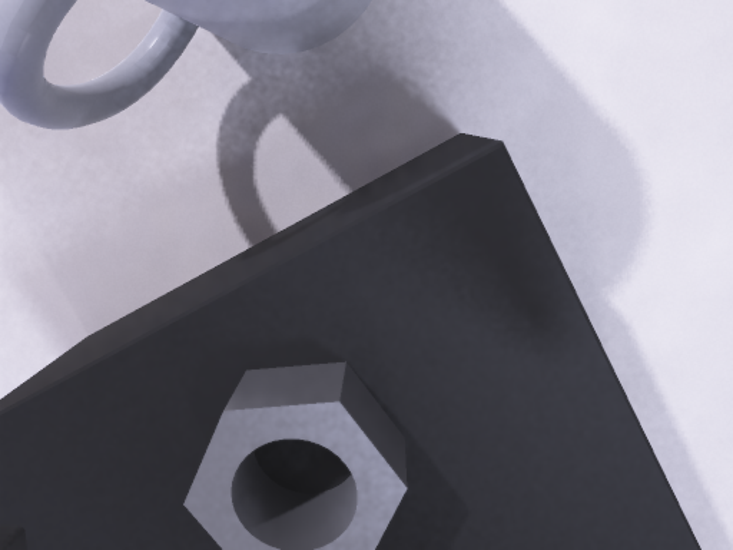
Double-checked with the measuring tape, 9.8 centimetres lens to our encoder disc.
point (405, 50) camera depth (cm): 19.7
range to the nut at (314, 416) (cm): 12
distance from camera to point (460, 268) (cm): 13.3
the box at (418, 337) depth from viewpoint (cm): 13.7
